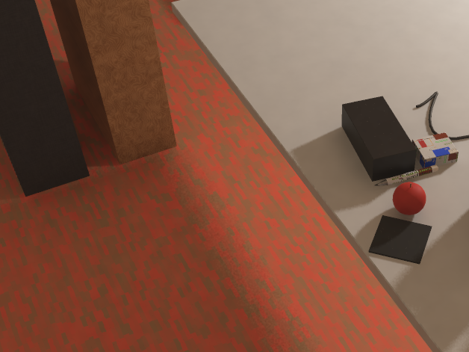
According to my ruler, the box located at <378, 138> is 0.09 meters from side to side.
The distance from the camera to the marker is 1.32 meters.
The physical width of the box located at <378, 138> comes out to 0.09 meters.
